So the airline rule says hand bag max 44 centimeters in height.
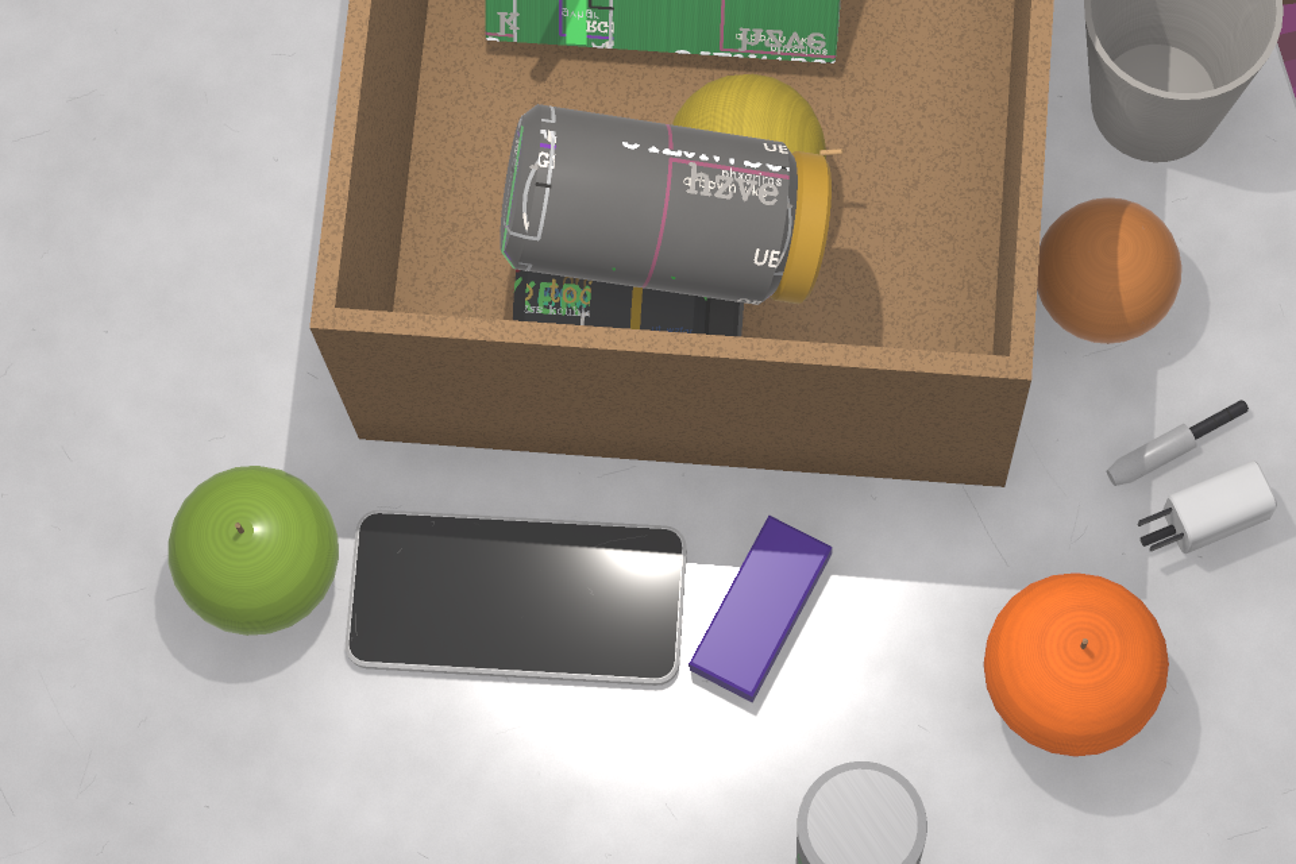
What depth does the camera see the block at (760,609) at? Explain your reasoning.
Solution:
Physical size ≈ 8.0 cm
Edge pixels: (719, 684), (801, 531)
Size in the image = √((801 − 719)² + (684 − 531)²) = 174 px
Focal length ≈ 3330 px
Depth = focal length × physical size ÷ size in the image = 3330 × 8.0 ÷ 174 = 153.1 cm
